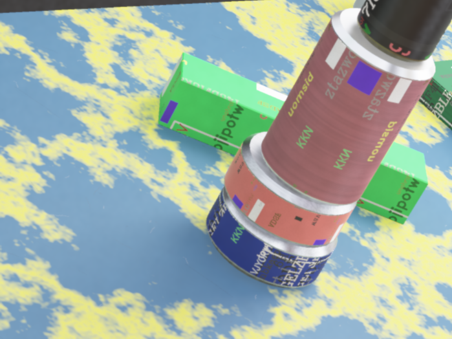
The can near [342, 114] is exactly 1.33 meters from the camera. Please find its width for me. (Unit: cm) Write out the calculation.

Depth = 133.0 cm (as stated)
Endpoints: (296, 82), (394, 140)
Size in the image = √((394 − 296)² + (140 − 82)²) = 114 px
Focal length ≈ 1870 px
True size = depth × size in the image / focal length = 133.0 × 114 / 1870 = 8.1 cm
